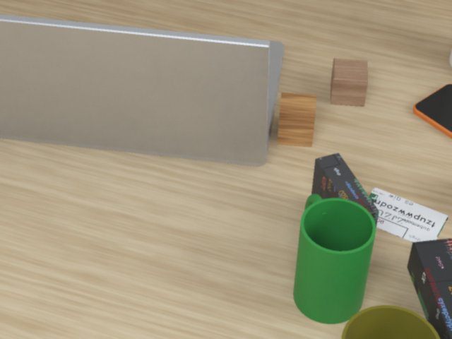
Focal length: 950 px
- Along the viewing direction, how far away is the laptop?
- 0.973 metres
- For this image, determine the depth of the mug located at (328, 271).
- 0.86 metres
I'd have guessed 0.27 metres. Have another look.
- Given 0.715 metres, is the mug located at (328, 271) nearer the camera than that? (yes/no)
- no
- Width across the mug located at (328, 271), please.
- 0.066 metres
